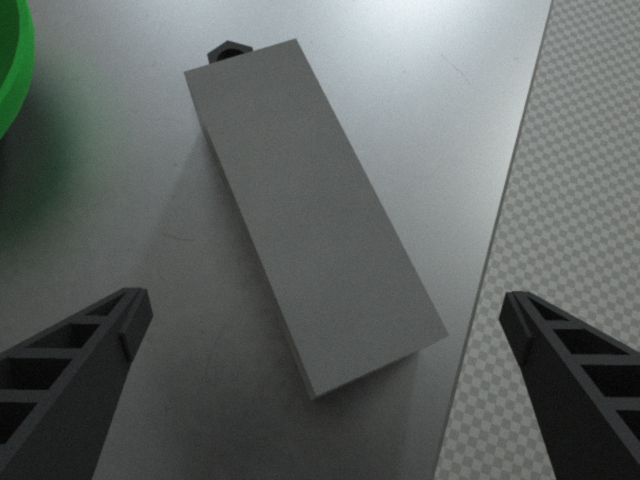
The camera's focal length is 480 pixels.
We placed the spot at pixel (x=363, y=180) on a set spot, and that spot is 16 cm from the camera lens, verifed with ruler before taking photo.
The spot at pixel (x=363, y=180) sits 16 cm from the camera.
